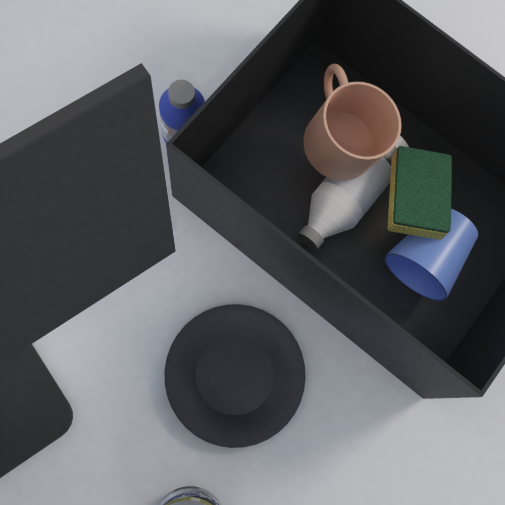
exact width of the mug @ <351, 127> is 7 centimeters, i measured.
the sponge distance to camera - 55 centimeters
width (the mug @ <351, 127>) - 7 centimeters
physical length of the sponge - 8 centimeters
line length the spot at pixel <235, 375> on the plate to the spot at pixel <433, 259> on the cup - 20 centimeters
